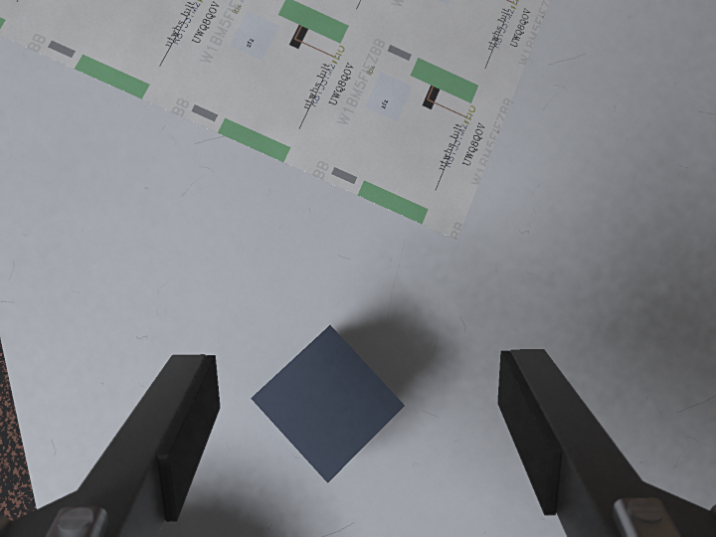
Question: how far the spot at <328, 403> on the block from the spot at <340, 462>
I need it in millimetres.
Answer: about 21 millimetres

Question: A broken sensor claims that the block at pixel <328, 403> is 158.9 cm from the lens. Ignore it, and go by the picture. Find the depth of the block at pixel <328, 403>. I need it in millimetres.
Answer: about 224 millimetres

